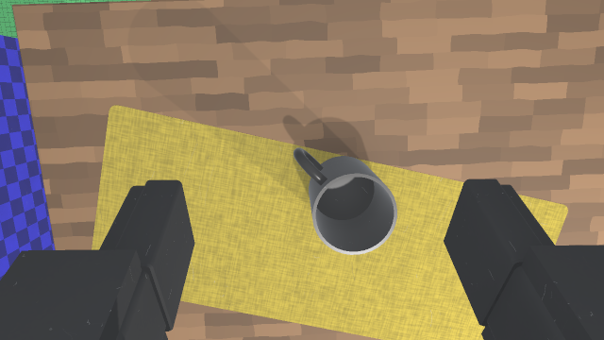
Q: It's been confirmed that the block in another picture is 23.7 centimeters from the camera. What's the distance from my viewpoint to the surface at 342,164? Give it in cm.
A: 37.4
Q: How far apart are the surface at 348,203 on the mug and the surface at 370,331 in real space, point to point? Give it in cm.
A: 16.6
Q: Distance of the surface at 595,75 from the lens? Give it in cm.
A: 40.8
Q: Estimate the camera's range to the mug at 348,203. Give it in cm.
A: 42.7
